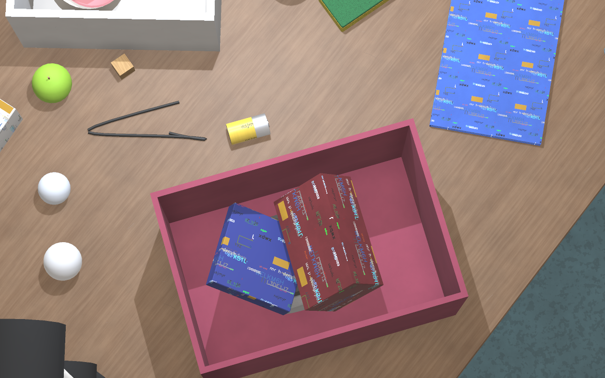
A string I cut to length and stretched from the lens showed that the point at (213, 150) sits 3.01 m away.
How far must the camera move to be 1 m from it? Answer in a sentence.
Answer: That would be 2.01 m.
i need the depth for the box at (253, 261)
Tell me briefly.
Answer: 2.82 m from the camera.
